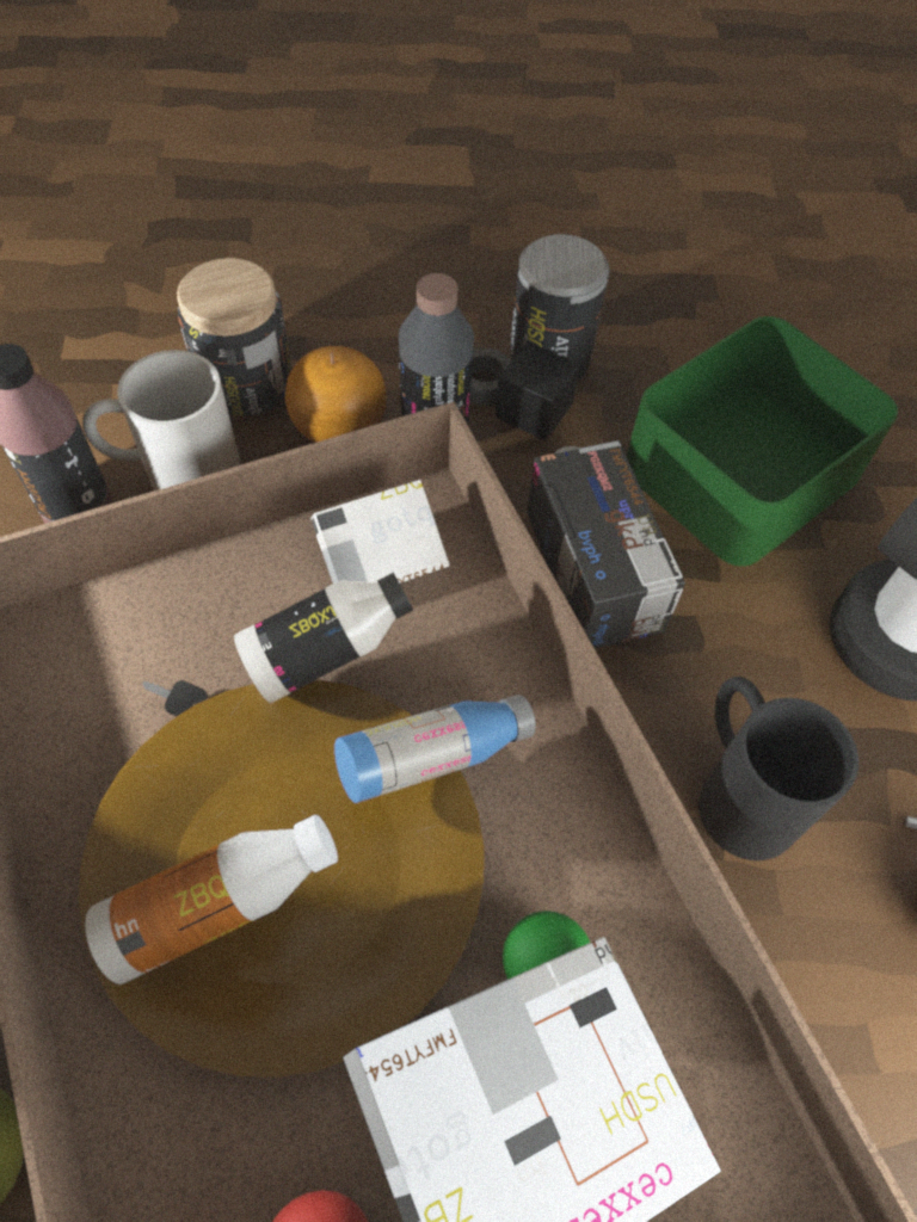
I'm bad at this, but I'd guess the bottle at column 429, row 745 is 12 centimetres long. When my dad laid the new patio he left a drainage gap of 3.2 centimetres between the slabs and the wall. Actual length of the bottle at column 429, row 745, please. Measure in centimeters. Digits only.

13.4

